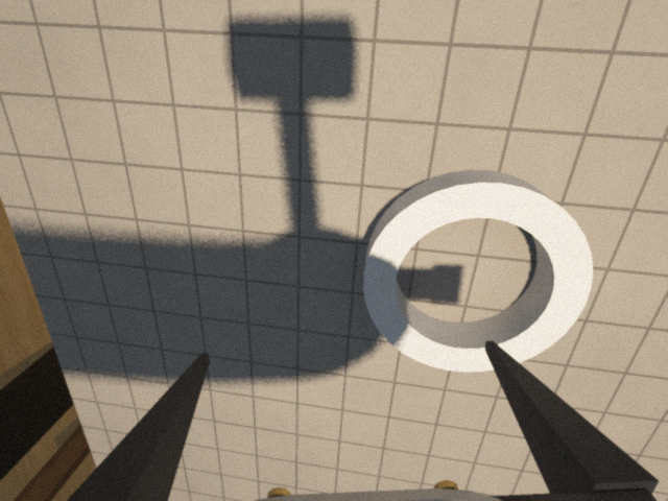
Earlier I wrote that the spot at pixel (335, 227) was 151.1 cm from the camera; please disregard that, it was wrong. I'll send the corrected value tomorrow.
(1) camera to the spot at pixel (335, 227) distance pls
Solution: 20.9 cm
